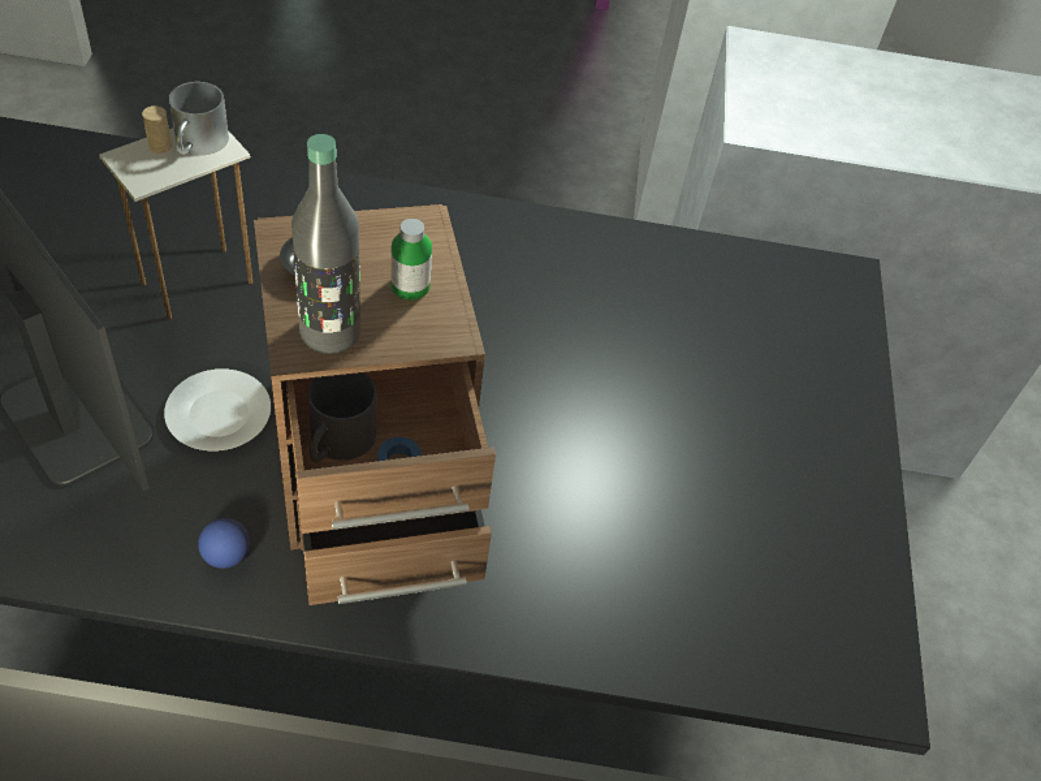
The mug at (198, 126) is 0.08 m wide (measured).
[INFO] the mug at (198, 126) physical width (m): 0.08
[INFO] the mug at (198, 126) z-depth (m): 1.75
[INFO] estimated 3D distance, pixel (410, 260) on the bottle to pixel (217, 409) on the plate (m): 0.58
